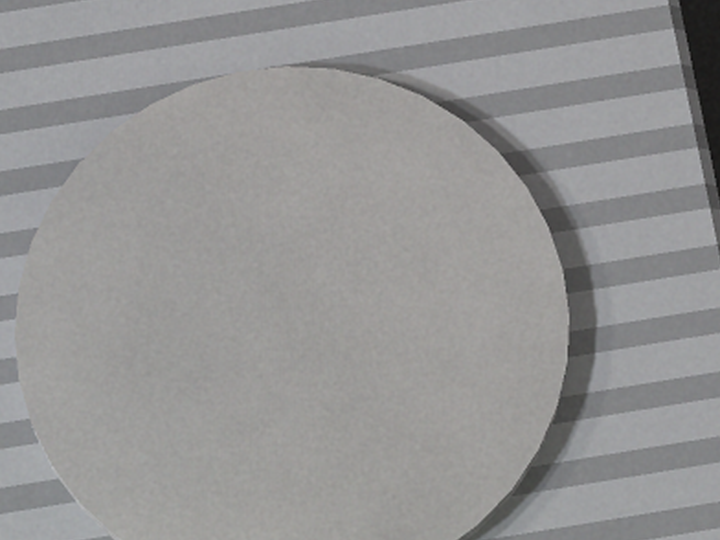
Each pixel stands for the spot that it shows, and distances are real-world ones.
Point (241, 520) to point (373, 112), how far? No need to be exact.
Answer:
7 cm
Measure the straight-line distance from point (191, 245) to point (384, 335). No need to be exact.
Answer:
3 cm
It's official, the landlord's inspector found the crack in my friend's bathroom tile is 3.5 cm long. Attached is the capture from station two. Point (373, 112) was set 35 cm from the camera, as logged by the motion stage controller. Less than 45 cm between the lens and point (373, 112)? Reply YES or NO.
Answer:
YES
